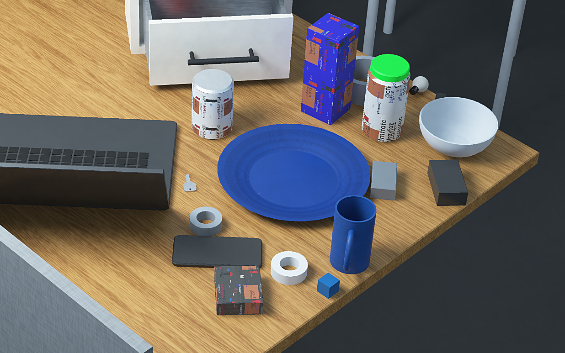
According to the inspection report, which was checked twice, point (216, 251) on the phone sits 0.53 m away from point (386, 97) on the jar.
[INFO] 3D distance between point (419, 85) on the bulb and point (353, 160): 0.32 m.
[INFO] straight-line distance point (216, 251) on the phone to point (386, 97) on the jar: 0.53 m.
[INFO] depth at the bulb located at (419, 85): 3.07 m.
